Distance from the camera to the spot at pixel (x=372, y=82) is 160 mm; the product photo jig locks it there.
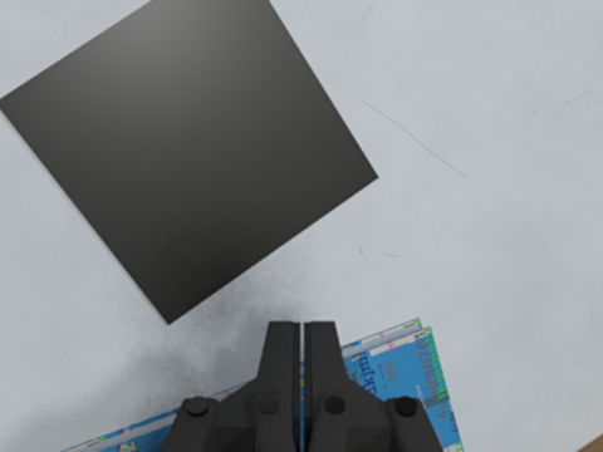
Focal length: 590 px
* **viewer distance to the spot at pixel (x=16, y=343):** 152 mm
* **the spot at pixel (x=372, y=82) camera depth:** 160 mm
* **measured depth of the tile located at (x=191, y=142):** 151 mm
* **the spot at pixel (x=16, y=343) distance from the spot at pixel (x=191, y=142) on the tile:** 69 mm
